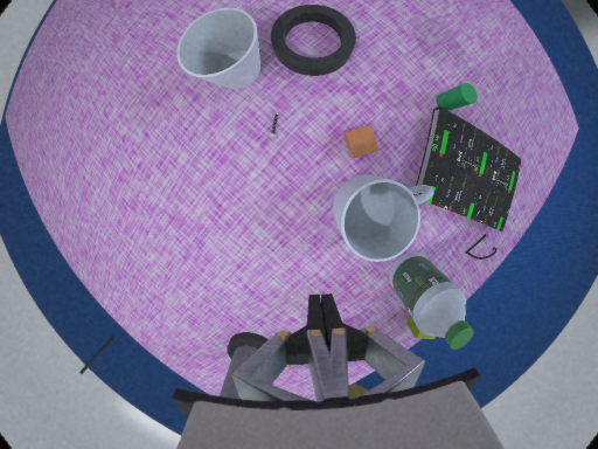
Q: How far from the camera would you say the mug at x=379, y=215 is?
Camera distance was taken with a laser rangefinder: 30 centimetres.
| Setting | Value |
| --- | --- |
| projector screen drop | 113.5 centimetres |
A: 30 centimetres
